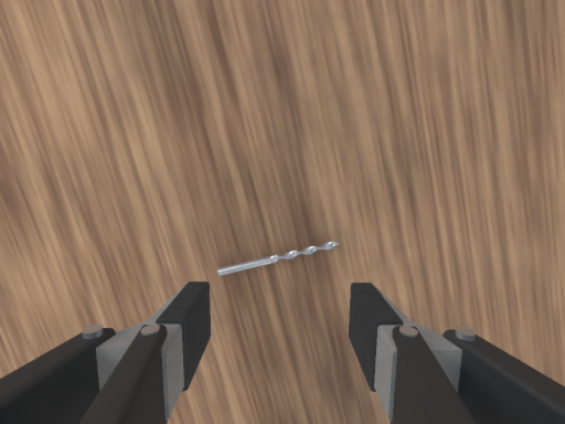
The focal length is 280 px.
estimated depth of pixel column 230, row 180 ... 0.141 m
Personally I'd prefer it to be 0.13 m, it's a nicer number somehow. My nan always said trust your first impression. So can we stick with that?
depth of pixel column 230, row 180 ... 0.141 m
